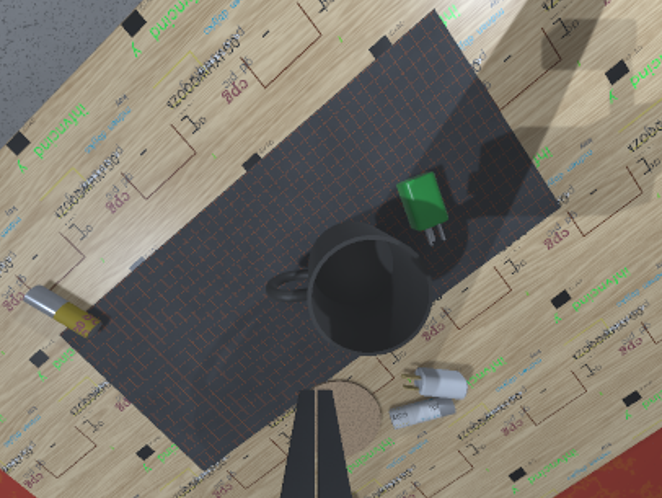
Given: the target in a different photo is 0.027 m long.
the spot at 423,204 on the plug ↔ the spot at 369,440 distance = 0.274 m
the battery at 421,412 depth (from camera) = 0.364 m
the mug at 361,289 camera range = 0.353 m
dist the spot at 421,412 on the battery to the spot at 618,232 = 0.279 m
